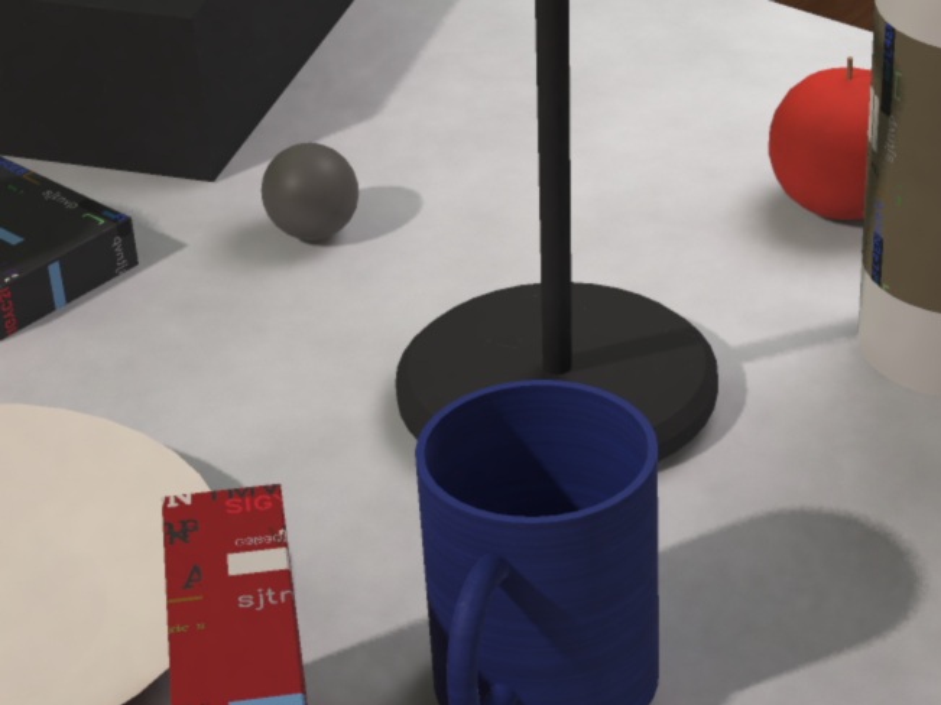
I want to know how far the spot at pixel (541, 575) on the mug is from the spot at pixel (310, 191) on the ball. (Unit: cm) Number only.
34.4
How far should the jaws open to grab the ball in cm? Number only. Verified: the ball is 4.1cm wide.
4.1
